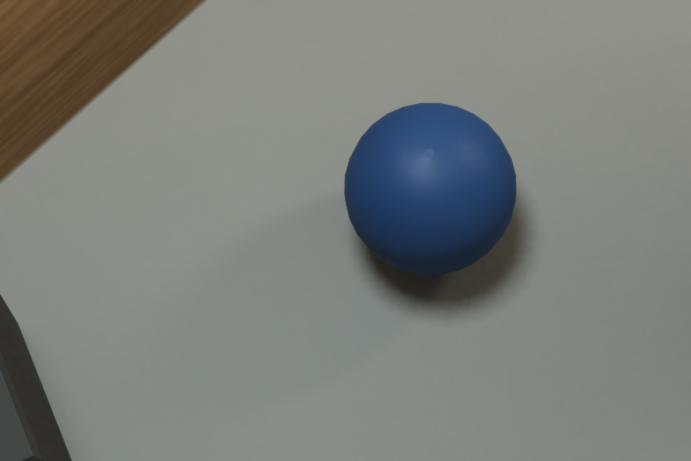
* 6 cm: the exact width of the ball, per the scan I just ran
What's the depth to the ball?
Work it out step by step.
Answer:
Physical span ≈ 6.0 cm (your figure)
Endpoints: (344, 188), (515, 188)
Apparent span = 515 − 344 = 171 px
Focal length ≈ 2000 px
Depth = focal length × physical span / apparent span = 2000 × 6.0 / 171 = 70.2 cm
